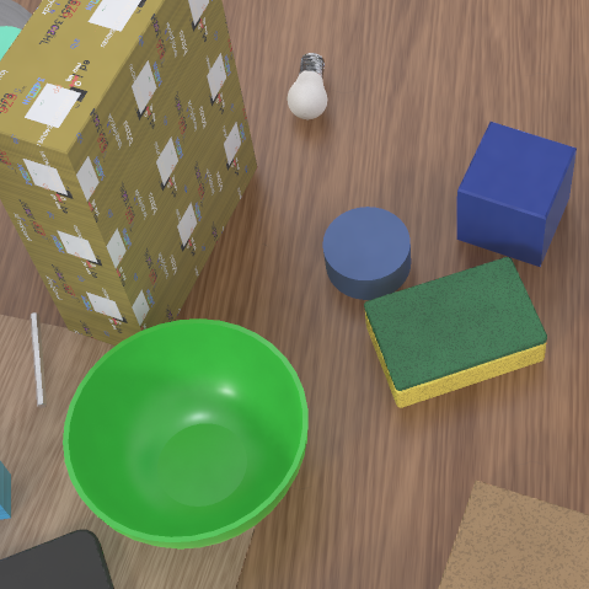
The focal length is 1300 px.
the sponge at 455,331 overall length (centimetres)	10
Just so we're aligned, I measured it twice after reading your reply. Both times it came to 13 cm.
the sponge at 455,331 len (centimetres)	13
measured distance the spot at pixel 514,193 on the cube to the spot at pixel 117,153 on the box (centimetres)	33
